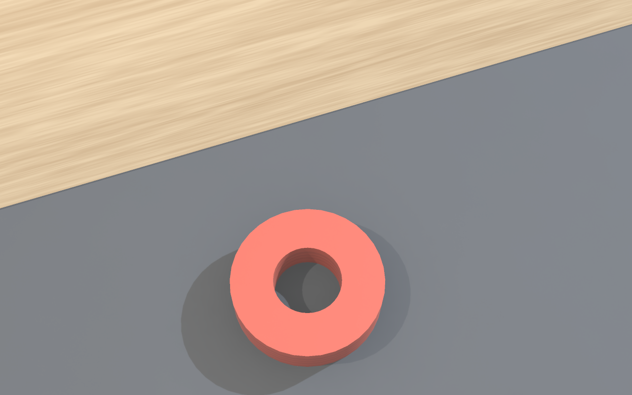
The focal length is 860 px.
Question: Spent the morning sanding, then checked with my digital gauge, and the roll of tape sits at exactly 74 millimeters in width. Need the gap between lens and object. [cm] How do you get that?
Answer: Actual size = 7.4 cm (from the question)
Edge pixels: (233, 306), (383, 269)
Size in pixels = √((383 - 233)² + (306 - 269)²) = 154 px
Depth = focal length × actual size / size in pixels = 860 × 7.4 / 154 = 41.3 cm
